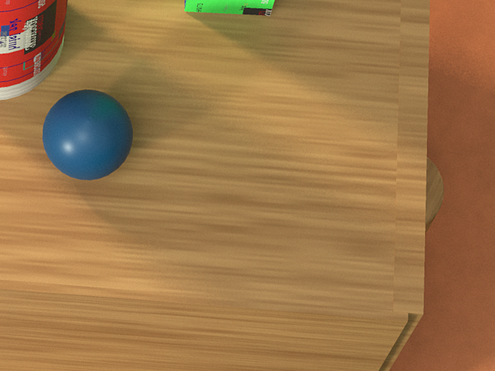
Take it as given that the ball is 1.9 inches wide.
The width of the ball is 1.9 inches.
